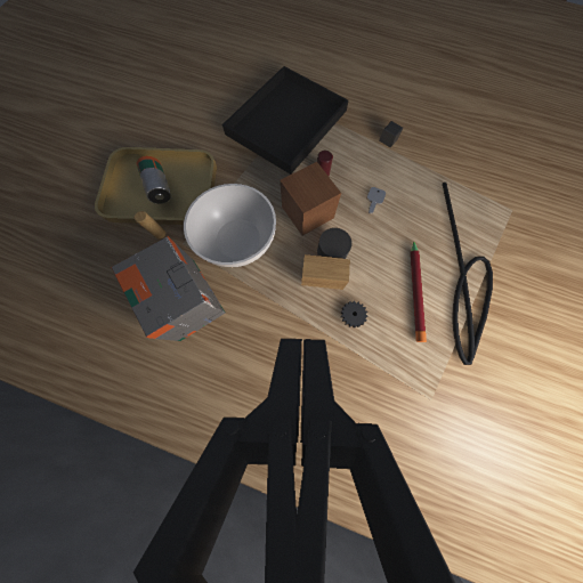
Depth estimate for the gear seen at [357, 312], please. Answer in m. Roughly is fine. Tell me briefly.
Roughly 0.31 m from the viewpoint.
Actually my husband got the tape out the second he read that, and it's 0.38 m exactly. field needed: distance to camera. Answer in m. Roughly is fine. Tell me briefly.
It's 0.38 m away.
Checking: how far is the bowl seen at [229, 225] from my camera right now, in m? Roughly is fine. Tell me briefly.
The camera is 0.43 m from the bowl seen at [229, 225].
